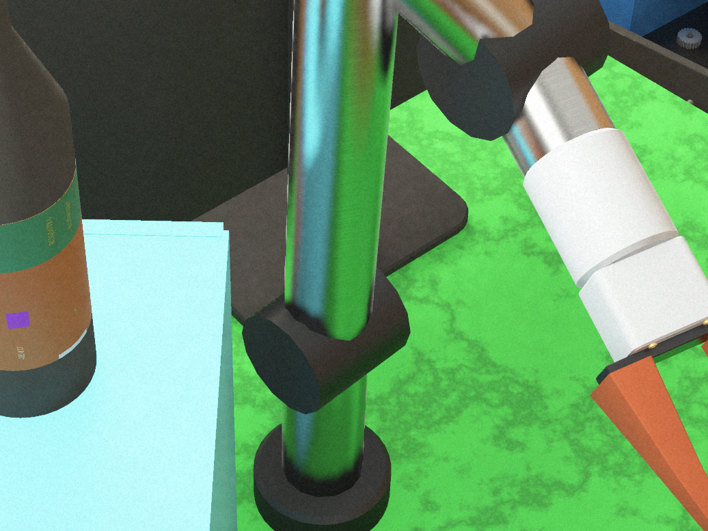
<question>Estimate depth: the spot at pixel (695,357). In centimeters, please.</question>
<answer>147.5 cm.</answer>
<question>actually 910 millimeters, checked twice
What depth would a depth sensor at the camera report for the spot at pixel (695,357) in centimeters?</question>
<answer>91 cm.</answer>
